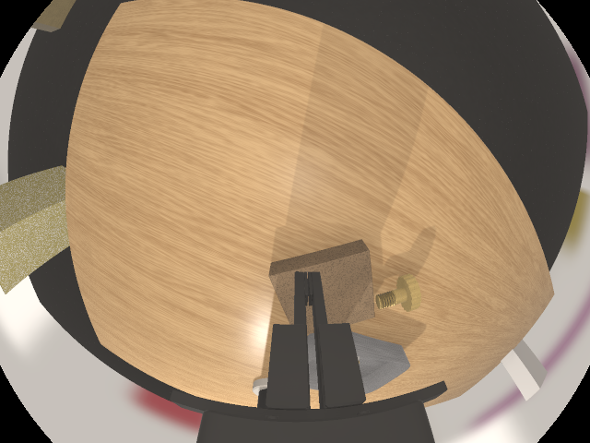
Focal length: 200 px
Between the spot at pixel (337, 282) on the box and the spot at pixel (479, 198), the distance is 9 inches.
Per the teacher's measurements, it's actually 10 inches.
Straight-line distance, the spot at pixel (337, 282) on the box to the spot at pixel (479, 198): 10 inches.
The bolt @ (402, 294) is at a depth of 9 inches.
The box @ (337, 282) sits 9 inches from the camera.
